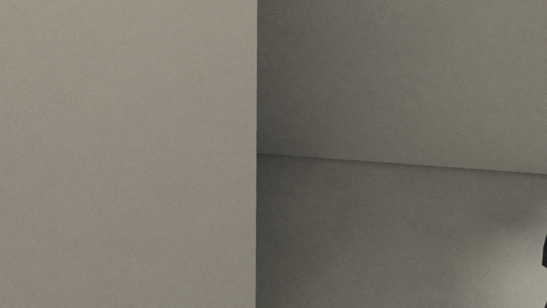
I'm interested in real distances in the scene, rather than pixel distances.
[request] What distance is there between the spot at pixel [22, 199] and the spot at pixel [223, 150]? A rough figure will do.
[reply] 15 centimetres
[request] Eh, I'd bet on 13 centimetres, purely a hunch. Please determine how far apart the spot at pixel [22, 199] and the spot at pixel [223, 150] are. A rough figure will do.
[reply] 15 centimetres
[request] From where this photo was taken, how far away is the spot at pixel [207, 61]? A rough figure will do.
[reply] 114 centimetres
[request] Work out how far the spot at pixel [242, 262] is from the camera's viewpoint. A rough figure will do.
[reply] 130 centimetres
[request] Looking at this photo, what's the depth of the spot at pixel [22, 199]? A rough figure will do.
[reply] 123 centimetres
